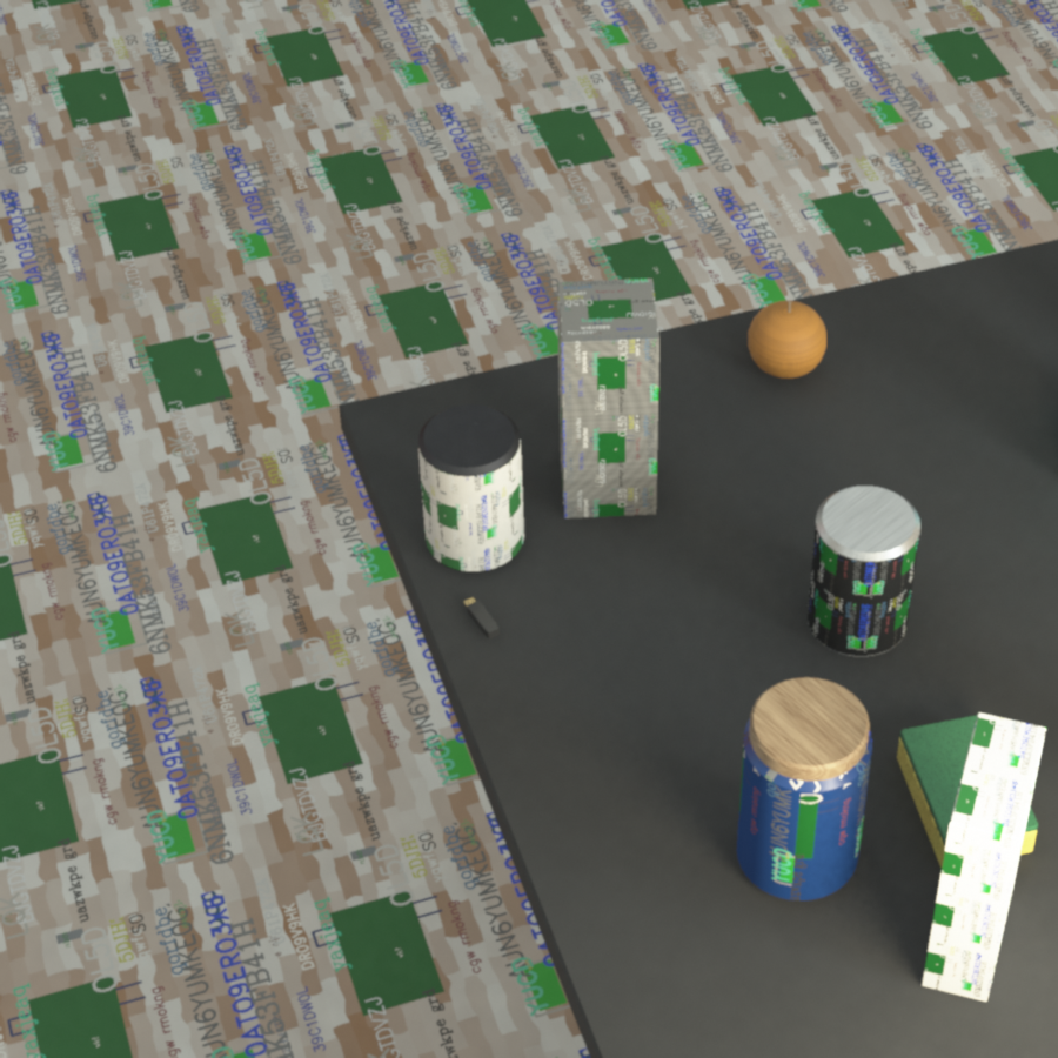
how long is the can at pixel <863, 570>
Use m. 0.12 metres
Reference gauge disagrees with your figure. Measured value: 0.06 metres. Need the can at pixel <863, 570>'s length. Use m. 0.06 metres
